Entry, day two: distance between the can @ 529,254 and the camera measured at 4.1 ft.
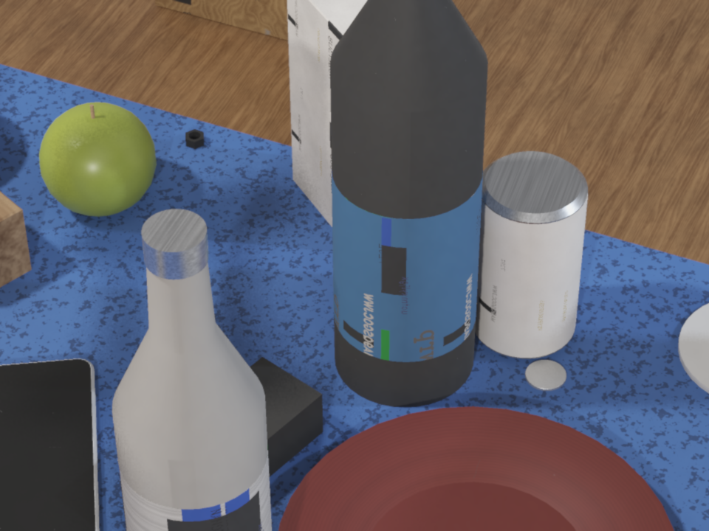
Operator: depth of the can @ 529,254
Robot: 4.1 ft
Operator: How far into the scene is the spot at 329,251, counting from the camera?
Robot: 4.6 ft
